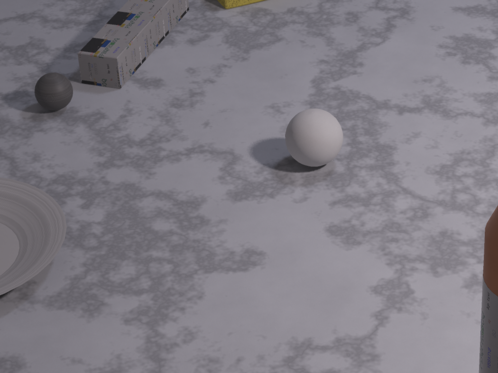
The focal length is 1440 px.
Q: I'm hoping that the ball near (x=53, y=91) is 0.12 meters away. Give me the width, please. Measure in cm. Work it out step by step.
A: Depth ≈ 150.1 cm
Opposite edges: (34, 91), (72, 91)
Size in pixels = 72 − 34 = 38 px
Real size = depth × size in pixels ÷ focal length = 150.1 × 38 ÷ 1440 = 4.0 cm
